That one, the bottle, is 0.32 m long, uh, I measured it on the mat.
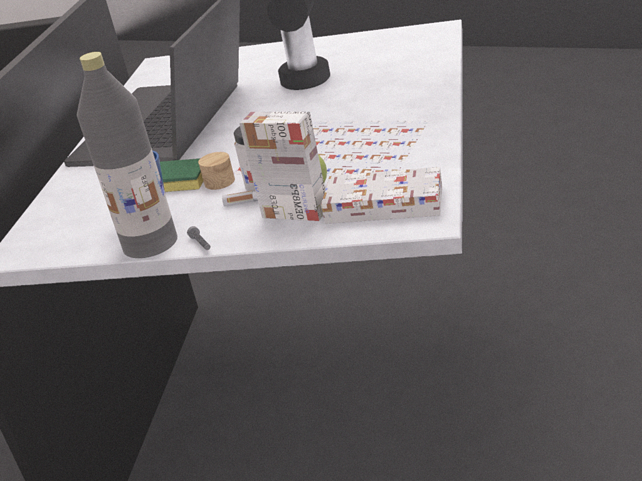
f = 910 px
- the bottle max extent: 0.32 m.
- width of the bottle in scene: 0.09 m.
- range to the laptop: 1.67 m.
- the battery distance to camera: 1.49 m.
